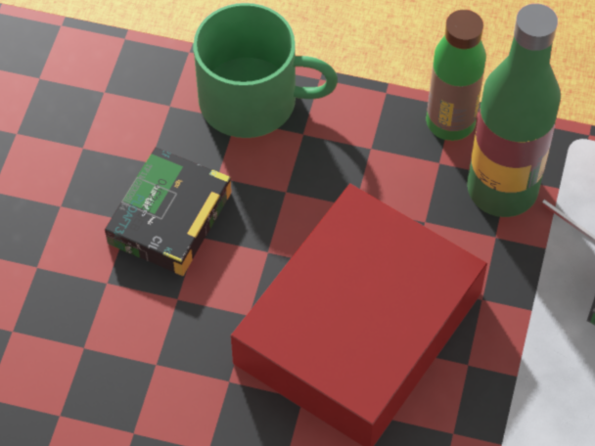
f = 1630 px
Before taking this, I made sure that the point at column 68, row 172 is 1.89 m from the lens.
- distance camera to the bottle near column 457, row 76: 1.8 m
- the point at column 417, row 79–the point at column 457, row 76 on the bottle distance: 1.31 m
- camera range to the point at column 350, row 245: 1.76 m
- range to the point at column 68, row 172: 1.89 m
